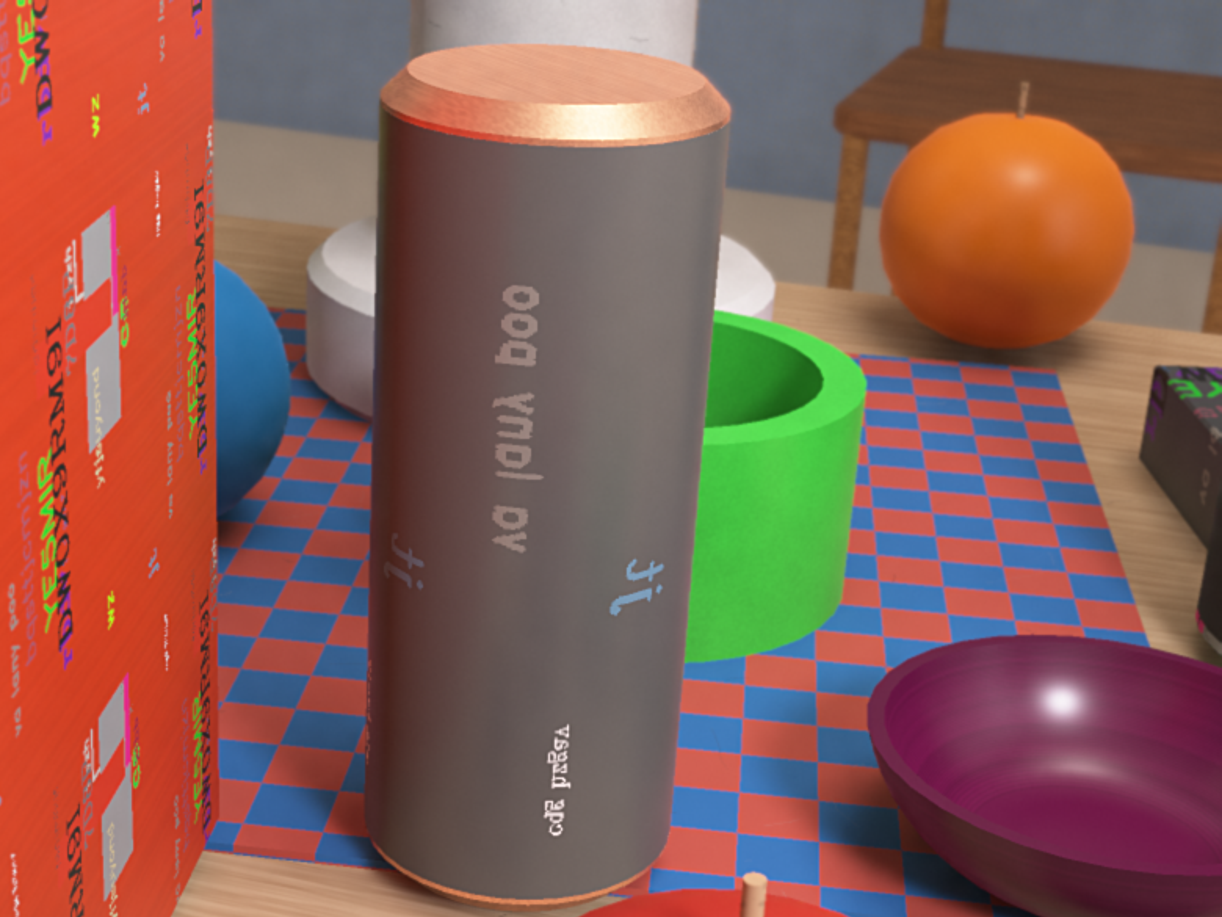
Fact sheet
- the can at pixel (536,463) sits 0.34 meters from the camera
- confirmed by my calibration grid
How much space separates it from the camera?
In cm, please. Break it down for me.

Distance from the camera = 34.0 cm (your figure)
Answer: 34.0 cm
